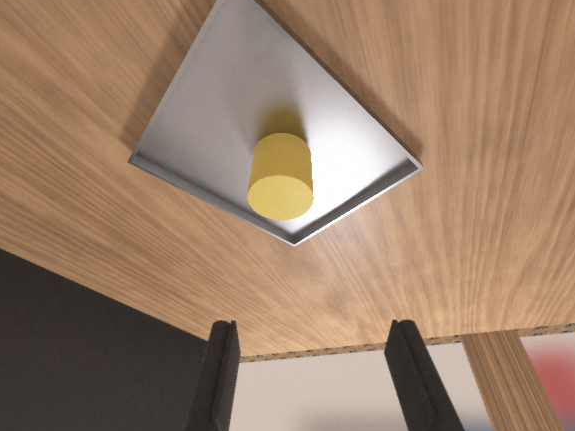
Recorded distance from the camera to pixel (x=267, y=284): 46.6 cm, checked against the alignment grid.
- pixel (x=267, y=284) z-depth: 46.6 cm.
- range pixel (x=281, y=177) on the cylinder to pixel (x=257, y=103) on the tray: 6.3 cm.
